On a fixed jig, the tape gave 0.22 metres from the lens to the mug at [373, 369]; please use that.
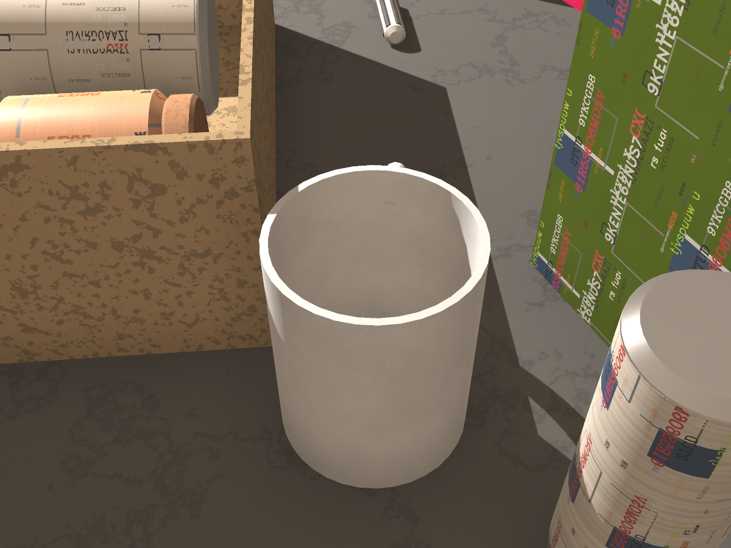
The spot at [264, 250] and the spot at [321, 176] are 0.035 metres apart.
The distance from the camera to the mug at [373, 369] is 0.22 metres.
